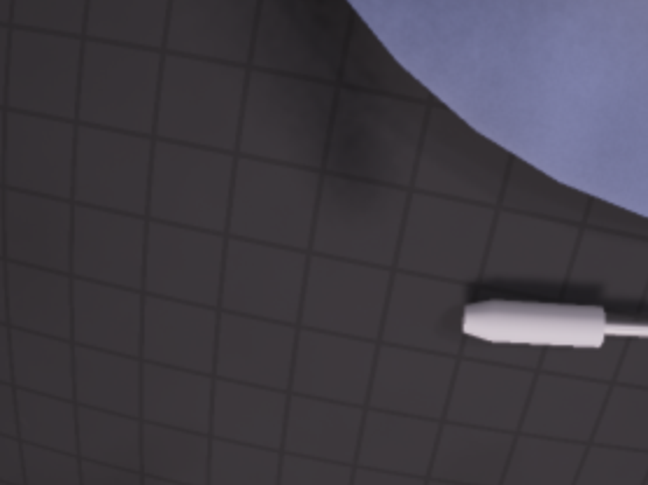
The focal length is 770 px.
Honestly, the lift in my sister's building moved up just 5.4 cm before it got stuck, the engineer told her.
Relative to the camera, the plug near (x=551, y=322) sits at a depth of 18.3 cm.
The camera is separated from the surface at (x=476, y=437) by 21.1 cm.
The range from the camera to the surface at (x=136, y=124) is 18.9 cm.
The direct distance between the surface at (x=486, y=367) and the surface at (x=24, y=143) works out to 13.7 cm.
